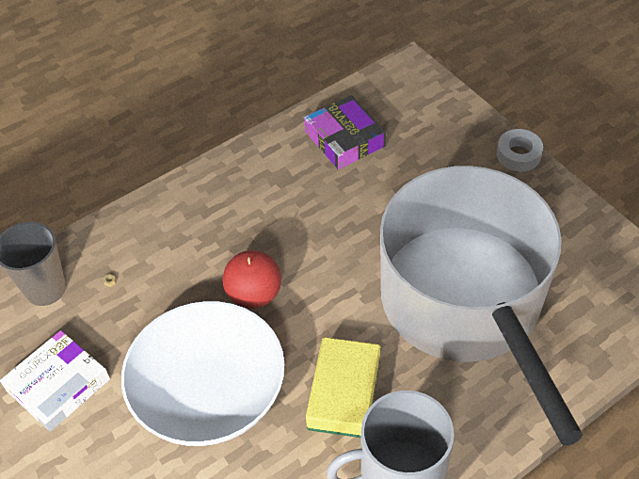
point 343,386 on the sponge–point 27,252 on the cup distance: 41.1 cm
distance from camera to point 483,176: 108.2 cm
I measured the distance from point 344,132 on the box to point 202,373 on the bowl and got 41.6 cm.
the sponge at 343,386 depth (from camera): 108.7 cm
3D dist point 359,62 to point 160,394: 150.4 cm
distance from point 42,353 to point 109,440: 13.9 cm
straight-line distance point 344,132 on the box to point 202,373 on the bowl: 41.6 cm
